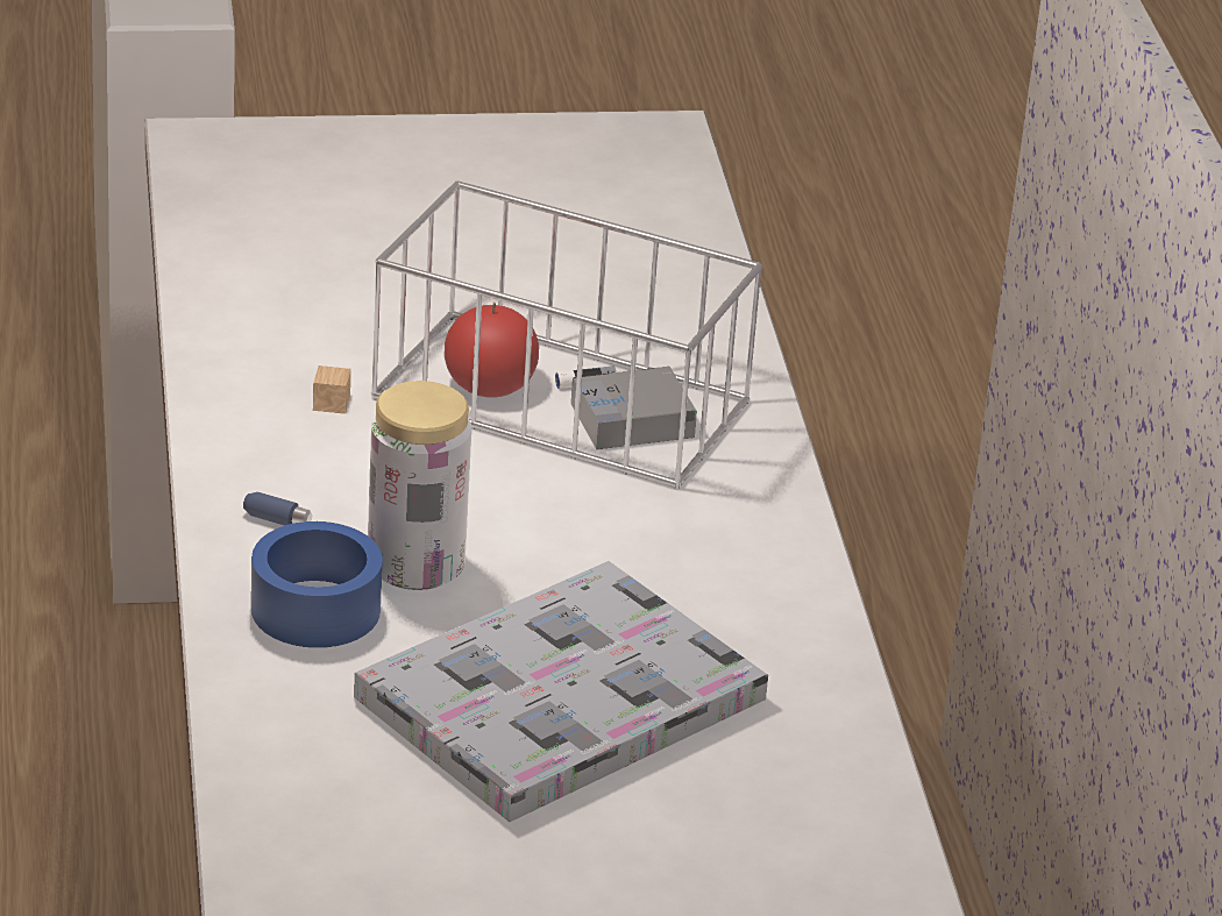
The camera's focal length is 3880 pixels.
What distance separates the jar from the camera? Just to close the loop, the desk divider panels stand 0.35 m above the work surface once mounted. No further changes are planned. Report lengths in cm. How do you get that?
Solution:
Real size ≈ 7.5 cm
Edge pixels: (369, 483), (468, 486)
Apparent size = √((468 − 369)² + (486 − 483)²) = 99 px
Depth = focal length × real size ÷ apparent size = 3880 × 7.5 ÷ 99 = 293.9 cm
